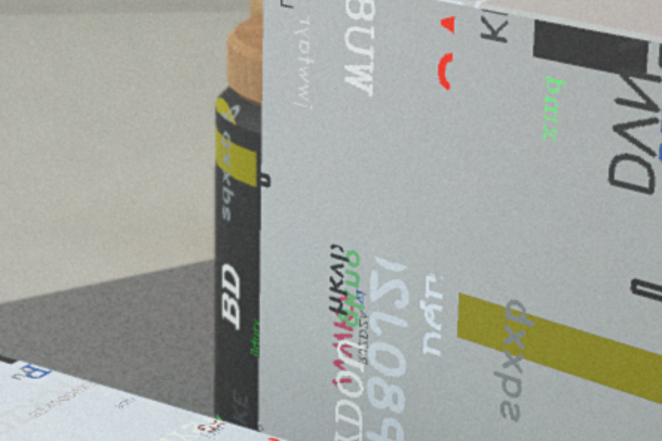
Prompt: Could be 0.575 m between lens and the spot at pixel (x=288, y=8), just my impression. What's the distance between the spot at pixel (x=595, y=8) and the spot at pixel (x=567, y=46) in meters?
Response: 0.012 m.

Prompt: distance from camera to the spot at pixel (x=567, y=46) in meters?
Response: 0.312 m.

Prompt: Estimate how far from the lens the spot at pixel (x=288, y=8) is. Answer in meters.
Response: 0.348 m.

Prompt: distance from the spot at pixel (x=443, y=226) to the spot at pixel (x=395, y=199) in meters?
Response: 0.011 m.

